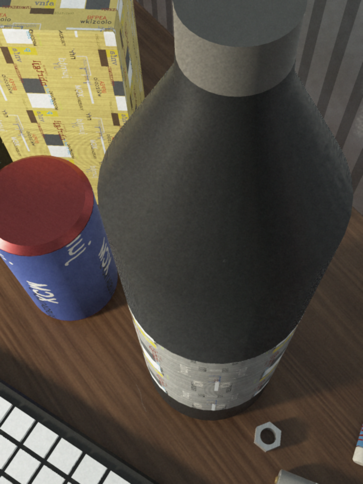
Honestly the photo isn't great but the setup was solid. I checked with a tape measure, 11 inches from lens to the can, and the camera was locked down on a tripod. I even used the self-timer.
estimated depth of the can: 11 inches
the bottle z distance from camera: 5.6 inches
